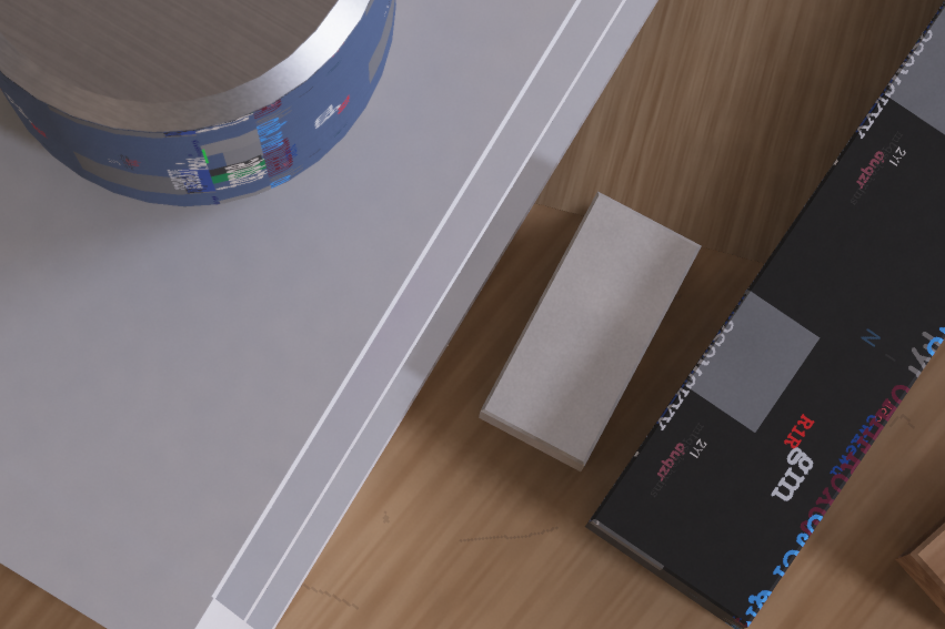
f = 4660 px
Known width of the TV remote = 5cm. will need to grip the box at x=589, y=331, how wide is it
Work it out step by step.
Distance from the camera ≈ 114.6 cm
Endpoints: (538, 304), (641, 359)
Span in the image = √((641 − 538)² + (359 − 304)²) = 117 px
True span = distance from the camera × span in the image ÷ focal length = 114.6 × 117 ÷ 4660 = 2.9 cm
